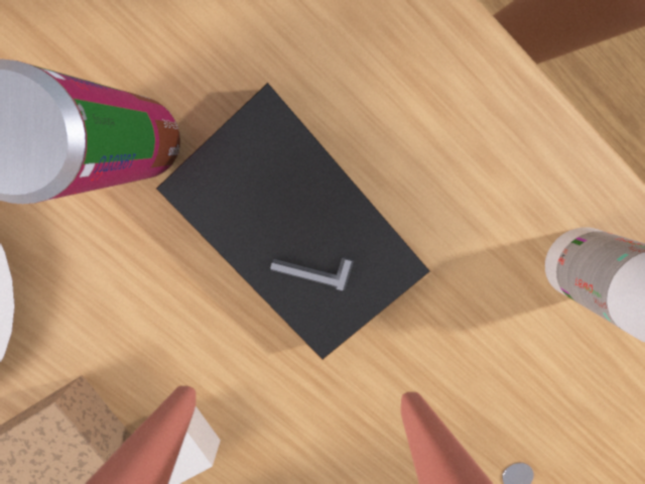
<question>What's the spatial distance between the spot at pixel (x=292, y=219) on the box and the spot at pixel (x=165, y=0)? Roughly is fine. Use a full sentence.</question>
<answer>Between the spot at pixel (x=292, y=219) on the box and the spot at pixel (x=165, y=0), the distance is 16 cm.</answer>
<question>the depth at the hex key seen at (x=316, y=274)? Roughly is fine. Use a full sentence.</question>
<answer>The distance between the lens and the hex key seen at (x=316, y=274) is 28 cm.</answer>
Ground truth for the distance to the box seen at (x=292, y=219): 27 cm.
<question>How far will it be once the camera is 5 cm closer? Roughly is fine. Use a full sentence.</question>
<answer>That would be 22 cm.</answer>
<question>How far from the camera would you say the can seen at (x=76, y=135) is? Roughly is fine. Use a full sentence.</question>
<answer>The camera sees the can seen at (x=76, y=135) at a depth of 16 cm.</answer>
